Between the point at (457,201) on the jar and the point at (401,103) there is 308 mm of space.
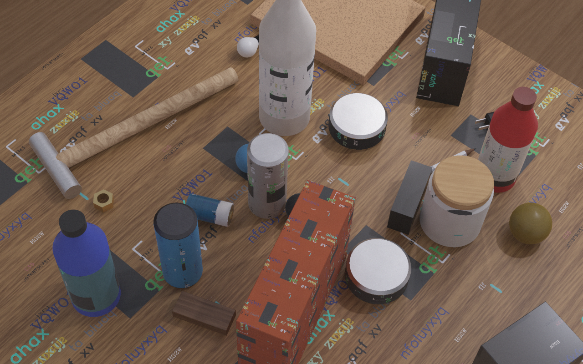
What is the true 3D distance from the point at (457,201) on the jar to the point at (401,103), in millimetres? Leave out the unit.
308
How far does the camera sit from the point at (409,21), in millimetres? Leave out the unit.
1661
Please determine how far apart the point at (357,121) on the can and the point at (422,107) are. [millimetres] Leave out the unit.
140
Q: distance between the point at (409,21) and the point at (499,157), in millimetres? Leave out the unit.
368
